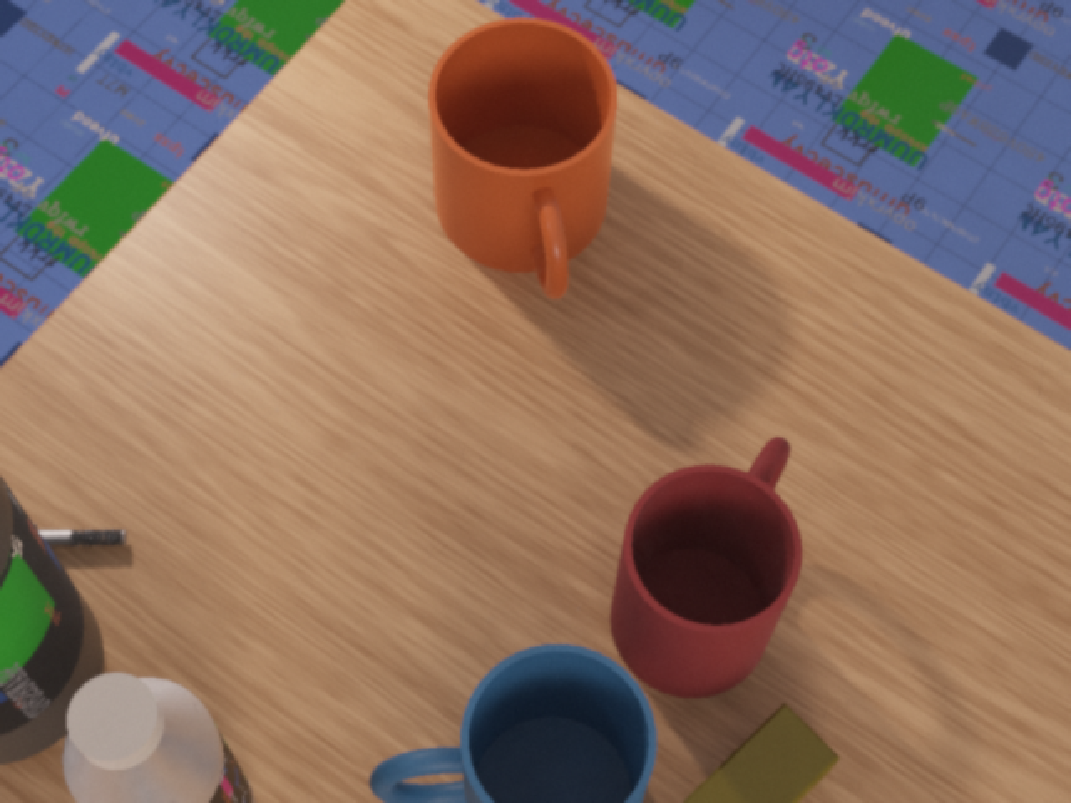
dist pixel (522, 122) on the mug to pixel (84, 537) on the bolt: 29.4 cm.
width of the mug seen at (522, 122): 8.1 cm.
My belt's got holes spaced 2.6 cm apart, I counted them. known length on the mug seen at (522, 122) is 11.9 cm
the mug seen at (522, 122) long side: 11.9 cm.
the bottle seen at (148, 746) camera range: 58.5 cm.
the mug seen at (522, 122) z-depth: 87.3 cm.
